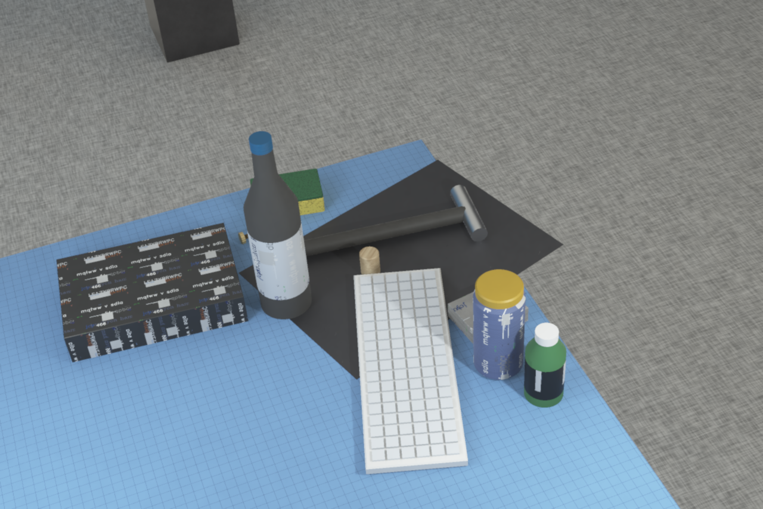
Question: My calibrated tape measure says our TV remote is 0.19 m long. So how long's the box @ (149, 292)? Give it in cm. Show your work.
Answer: Depth ≈ 168.0 cm
Endpoints: (61, 311), (236, 270)
Apparent span = √((236 - 61)² + (311 - 270)²) = 180 px
Focal length ≈ 1160 px
Actual span = depth × apparent span / focal length = 168.0 × 180 / 1160 = 26.1 cm
